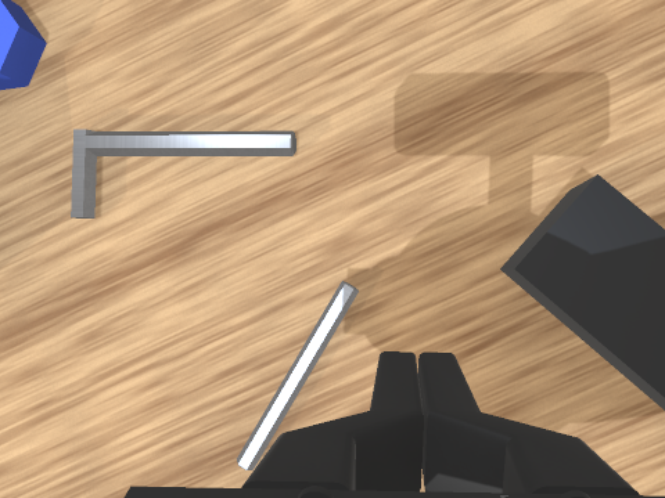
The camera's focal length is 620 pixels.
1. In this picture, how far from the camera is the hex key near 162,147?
234 mm
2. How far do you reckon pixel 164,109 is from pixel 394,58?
90 mm
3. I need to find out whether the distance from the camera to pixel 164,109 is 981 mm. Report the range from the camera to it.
244 mm
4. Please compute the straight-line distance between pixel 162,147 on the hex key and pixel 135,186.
21 mm
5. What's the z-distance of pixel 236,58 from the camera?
240 mm
